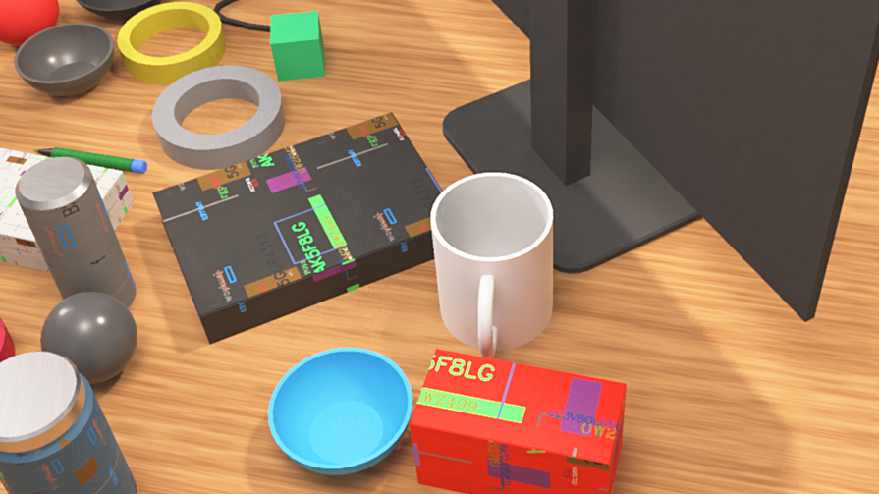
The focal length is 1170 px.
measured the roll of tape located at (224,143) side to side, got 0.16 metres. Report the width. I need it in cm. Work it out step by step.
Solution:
Physical size = 16.0 cm (from the question)
No estimate is needed, so the answer is 16.0 cm.
